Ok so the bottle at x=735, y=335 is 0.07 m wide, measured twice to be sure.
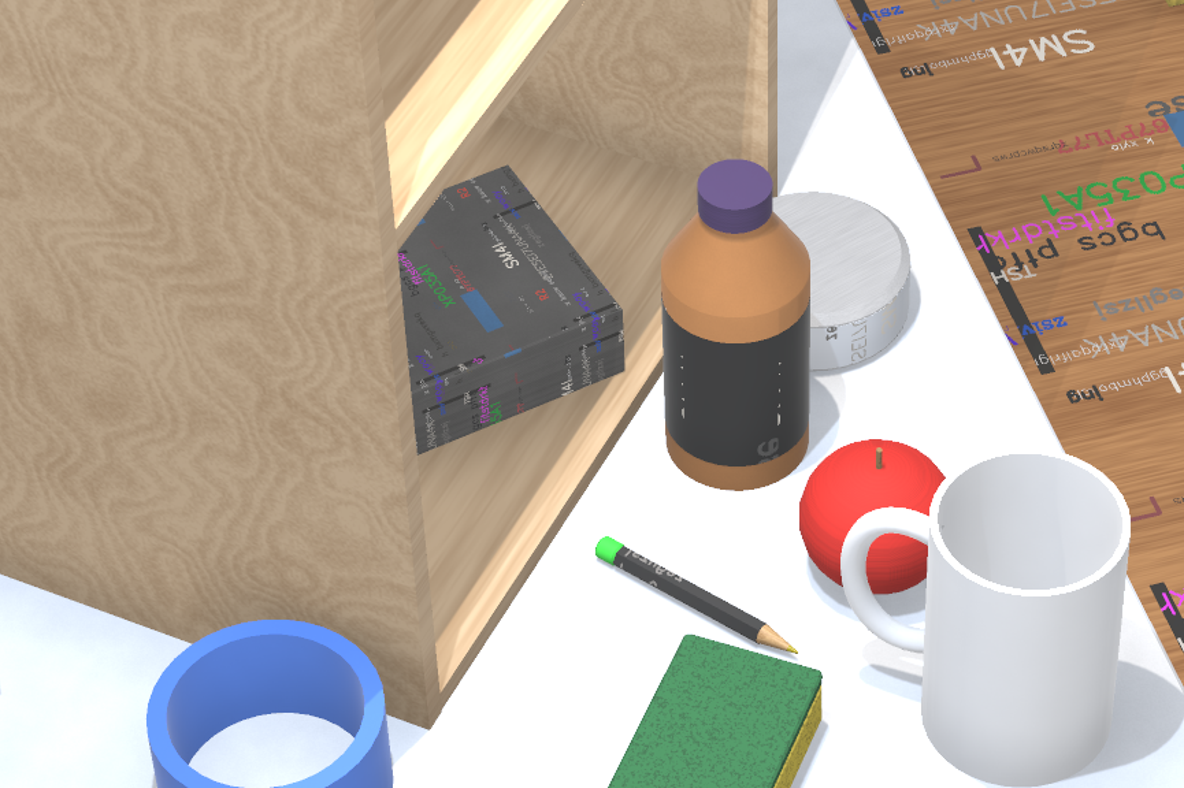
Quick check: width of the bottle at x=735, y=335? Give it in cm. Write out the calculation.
Physical size = 7.0 cm (from the question)
There's nothing to calculate: the width is 7.0 cm.
